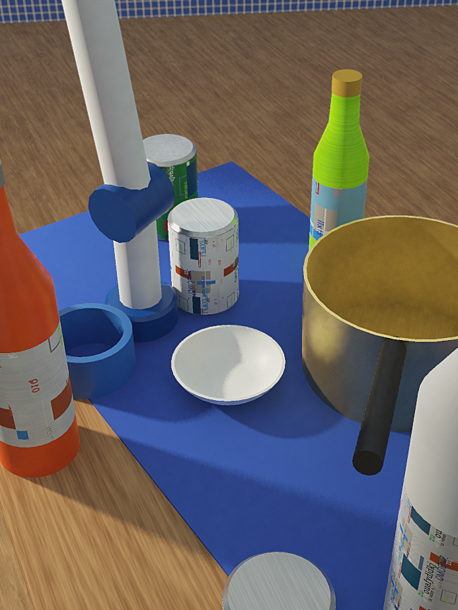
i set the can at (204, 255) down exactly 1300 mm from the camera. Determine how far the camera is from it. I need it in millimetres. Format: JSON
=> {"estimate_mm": 1300}
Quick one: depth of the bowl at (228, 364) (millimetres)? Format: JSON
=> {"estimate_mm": 1281}
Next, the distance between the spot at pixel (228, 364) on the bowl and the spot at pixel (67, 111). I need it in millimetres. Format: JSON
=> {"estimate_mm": 3360}
